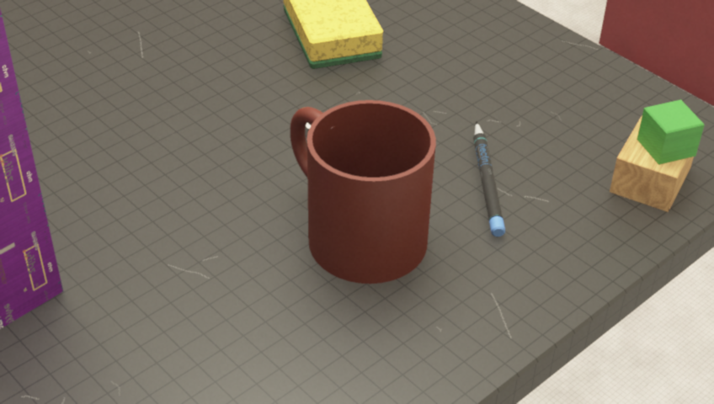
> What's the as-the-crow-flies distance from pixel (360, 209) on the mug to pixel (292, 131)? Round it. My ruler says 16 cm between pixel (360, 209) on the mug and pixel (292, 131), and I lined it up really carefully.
16 cm
